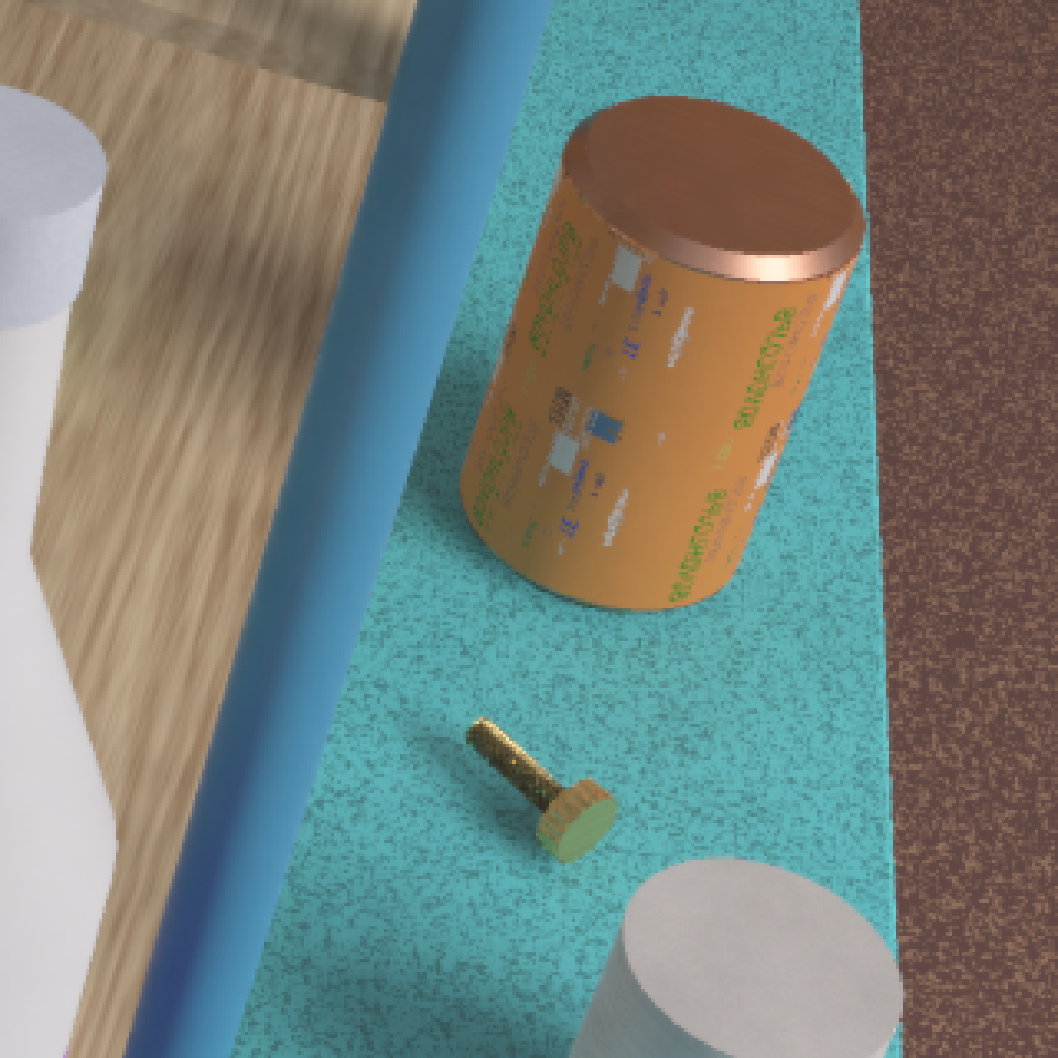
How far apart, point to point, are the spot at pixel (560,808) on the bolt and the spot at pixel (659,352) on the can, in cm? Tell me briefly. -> They're about 11.2 cm apart.
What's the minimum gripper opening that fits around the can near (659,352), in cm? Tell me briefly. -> About 7.2 cm.
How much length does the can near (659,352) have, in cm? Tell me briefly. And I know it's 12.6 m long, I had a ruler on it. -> That 12.6 m doesn't fit this picture. I'd estimate 12.6 cm.
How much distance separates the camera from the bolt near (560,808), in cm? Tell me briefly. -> Approximately 81.4 cm.
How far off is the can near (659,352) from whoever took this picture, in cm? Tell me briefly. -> I'd say 84.4 cm.
